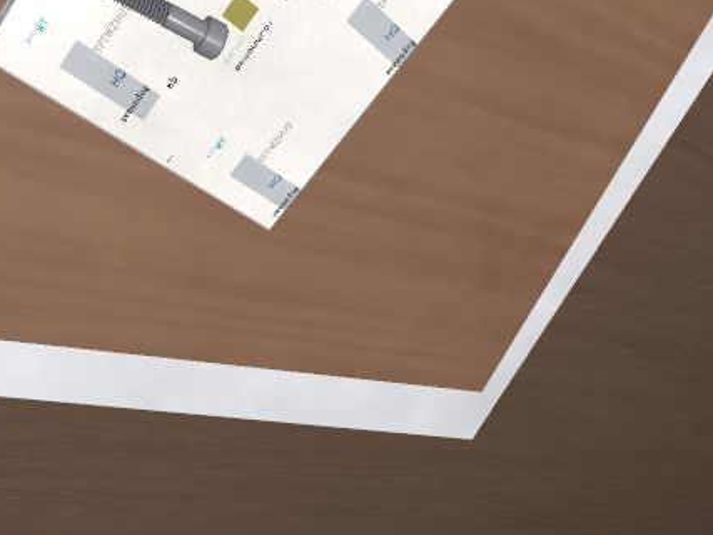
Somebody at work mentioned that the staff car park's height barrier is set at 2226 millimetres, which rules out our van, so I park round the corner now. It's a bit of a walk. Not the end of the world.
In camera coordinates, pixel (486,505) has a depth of 1879 millimetres.
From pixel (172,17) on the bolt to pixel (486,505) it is 1901 millimetres.
